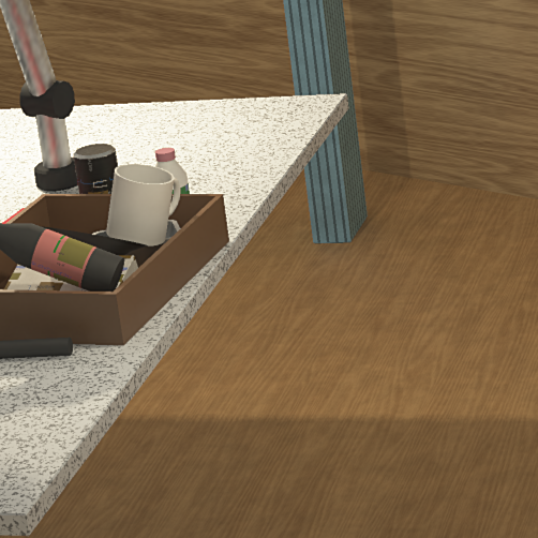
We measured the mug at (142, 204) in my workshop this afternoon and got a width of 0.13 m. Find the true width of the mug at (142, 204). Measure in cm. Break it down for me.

True size: about 13.0 cm (from the question)
No estimate is needed, so the answer is 13.0 cm.
